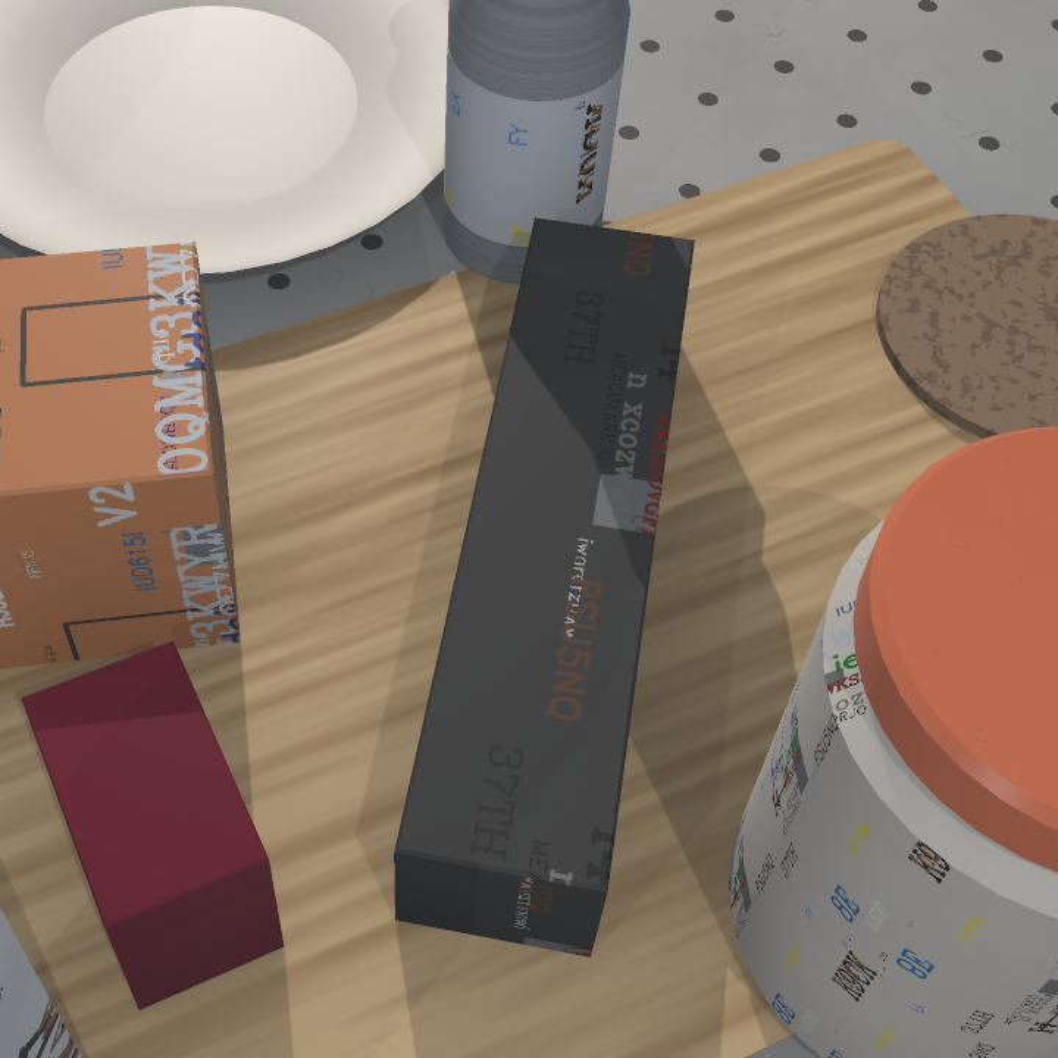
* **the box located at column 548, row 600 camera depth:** 34.4 cm
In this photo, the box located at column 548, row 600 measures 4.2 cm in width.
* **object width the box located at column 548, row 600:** 4.2 cm
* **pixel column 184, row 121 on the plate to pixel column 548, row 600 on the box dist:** 22.5 cm
